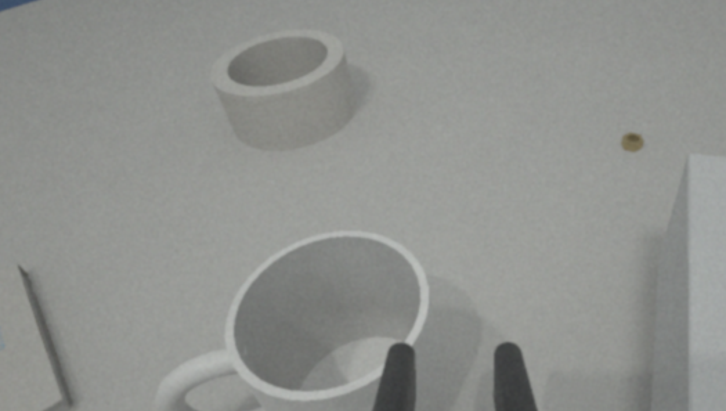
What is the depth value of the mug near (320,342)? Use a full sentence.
Relative to the camera, the mug near (320,342) sits at a depth of 266 mm.
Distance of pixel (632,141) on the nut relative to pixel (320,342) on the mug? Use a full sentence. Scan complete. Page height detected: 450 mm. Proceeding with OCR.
Measured in 3D, the distance from pixel (320,342) on the mug to pixel (632,141) on the nut is 249 mm.
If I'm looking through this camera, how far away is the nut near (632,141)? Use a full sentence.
In camera coordinates, the nut near (632,141) has a depth of 348 mm.
